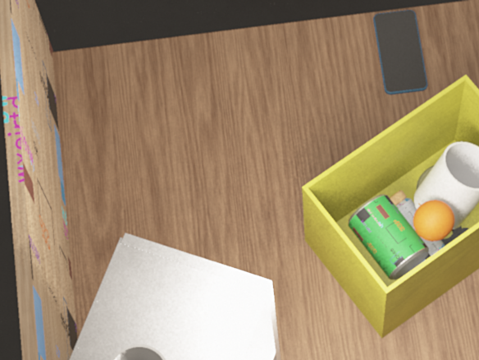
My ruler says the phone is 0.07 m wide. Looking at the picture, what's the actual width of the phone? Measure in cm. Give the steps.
Physical size = 7.0 cm, as given
So the width is 7.0 cm.
